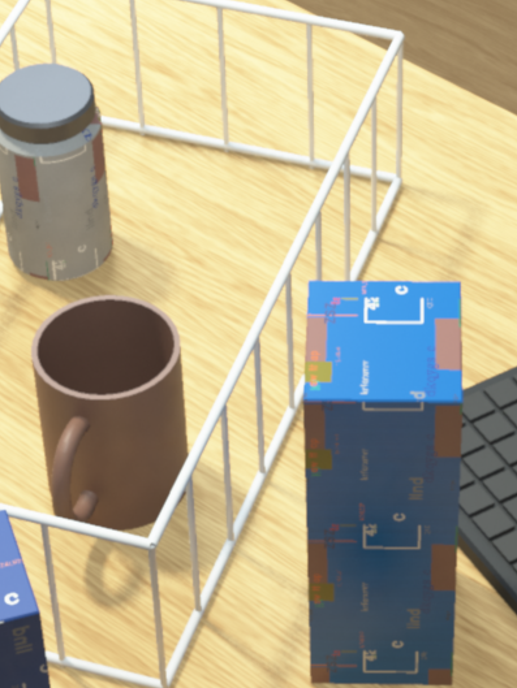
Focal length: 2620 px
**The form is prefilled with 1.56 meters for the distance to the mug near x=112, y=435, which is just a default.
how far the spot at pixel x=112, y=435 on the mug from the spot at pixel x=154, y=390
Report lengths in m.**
About 0.03 meters.

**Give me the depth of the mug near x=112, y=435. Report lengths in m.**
About 1.33 meters.

